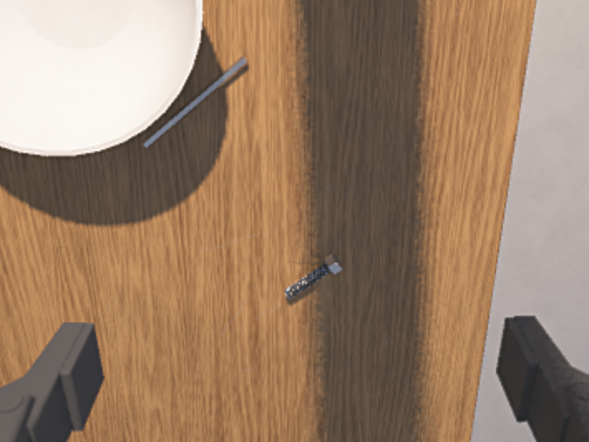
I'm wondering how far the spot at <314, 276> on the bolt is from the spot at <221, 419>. 0.149 meters
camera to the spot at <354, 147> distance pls Close to 0.354 meters.
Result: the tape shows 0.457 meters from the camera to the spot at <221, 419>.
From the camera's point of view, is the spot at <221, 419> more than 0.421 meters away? yep
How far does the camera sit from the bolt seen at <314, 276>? 0.387 meters from the camera.
